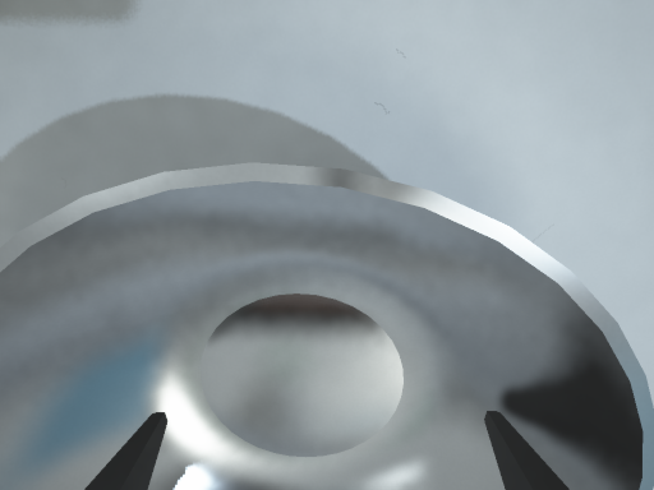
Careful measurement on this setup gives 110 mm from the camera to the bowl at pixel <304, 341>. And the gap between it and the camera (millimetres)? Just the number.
110
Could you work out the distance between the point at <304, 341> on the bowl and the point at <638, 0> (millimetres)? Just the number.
114
